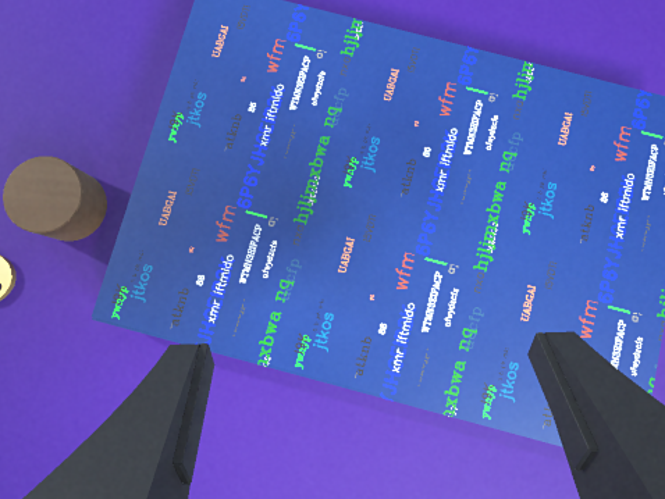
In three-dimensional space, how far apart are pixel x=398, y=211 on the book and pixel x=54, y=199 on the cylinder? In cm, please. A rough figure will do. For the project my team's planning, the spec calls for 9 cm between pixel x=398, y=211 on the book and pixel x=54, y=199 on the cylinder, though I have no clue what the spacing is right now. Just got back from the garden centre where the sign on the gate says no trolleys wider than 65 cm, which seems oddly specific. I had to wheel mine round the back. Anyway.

13 cm

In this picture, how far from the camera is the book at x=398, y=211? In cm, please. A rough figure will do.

18 cm

